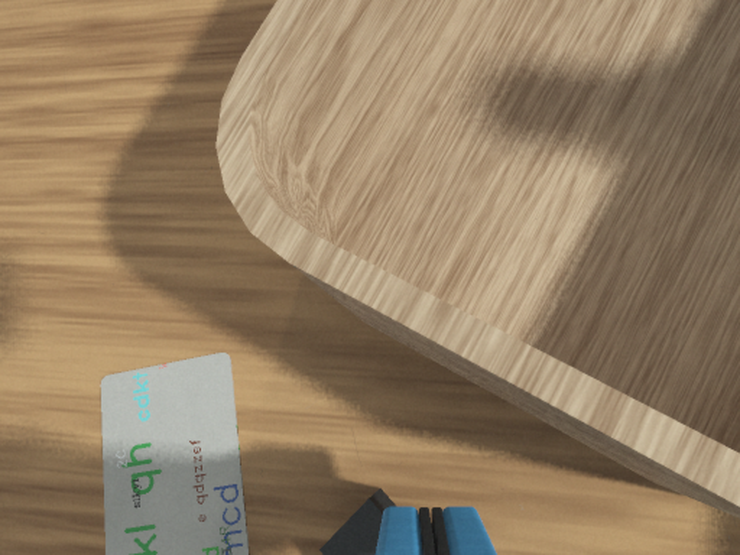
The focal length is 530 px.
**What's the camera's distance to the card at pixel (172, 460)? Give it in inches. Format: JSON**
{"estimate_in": 7.6}

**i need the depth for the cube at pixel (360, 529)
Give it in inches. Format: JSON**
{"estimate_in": 6.2}

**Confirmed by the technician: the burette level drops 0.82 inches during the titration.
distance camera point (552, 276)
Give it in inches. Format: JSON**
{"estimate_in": 7.2}

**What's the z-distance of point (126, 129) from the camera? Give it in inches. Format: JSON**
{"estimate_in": 9.2}

